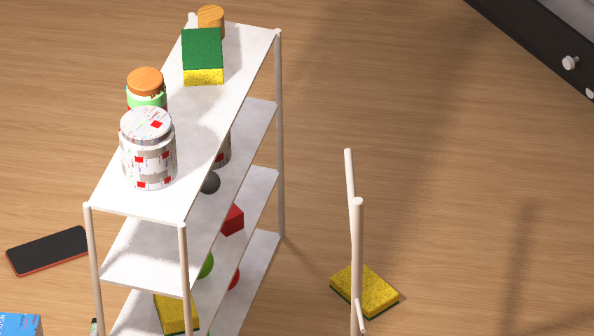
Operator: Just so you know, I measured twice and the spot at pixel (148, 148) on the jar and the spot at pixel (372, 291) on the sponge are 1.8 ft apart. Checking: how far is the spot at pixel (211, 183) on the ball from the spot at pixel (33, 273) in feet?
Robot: Straight line: 1.3 ft.
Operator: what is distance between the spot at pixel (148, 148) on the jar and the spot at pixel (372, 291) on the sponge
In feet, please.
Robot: I get 1.8 ft.
